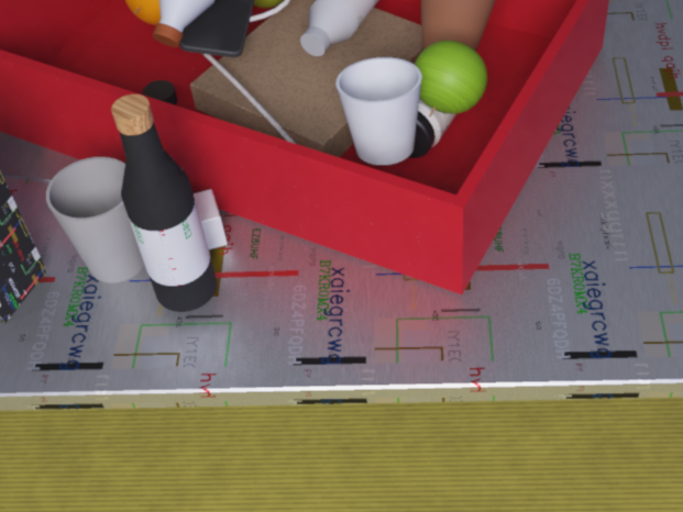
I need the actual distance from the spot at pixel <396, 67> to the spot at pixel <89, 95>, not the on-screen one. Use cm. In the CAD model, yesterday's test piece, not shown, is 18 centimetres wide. 30.5 centimetres.
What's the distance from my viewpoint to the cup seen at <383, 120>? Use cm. 97.1 centimetres.
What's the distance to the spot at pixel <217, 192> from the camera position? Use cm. 104.8 centimetres.
